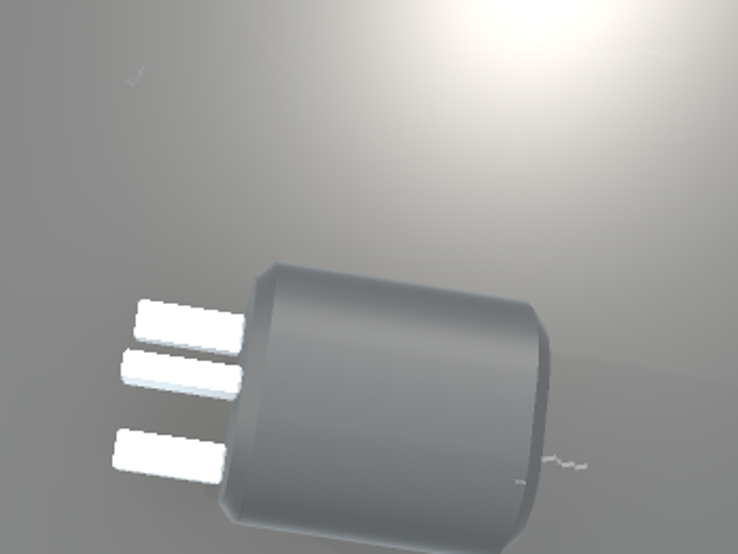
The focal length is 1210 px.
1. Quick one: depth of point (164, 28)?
approx. 8.8 inches
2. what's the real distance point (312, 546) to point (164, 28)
approx. 3.9 inches
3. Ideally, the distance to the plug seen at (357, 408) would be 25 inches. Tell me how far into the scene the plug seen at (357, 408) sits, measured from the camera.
approx. 6.8 inches
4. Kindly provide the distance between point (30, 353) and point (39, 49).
approx. 2.2 inches
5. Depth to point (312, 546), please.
approx. 8.1 inches
